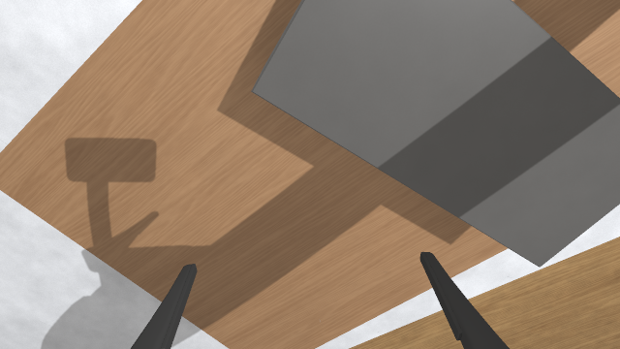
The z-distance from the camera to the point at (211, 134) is 29.2 centimetres.
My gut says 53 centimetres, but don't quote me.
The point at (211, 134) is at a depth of 29.2 centimetres.
